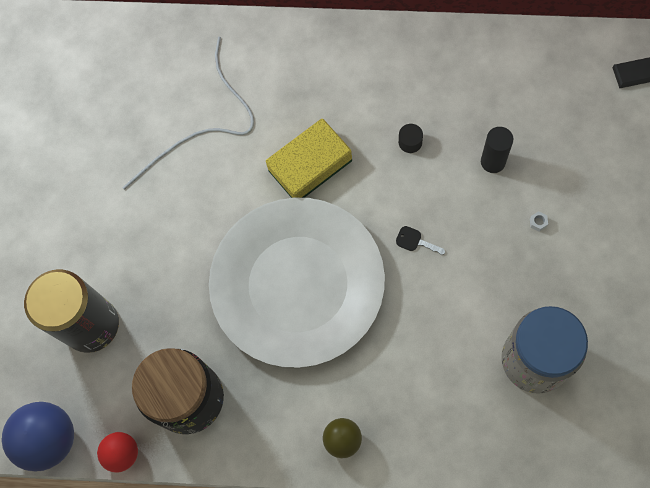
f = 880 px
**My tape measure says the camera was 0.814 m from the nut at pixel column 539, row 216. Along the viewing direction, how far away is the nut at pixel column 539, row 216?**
0.814 m

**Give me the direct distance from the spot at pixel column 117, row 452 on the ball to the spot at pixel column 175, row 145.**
0.297 m

